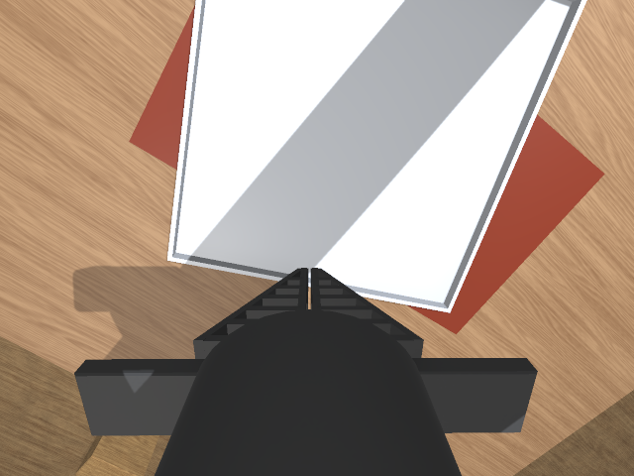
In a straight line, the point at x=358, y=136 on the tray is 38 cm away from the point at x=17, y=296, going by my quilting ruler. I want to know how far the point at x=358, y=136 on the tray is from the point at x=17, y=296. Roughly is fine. According to the information above, 38 cm.
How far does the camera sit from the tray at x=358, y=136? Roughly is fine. Depth: 33 cm.
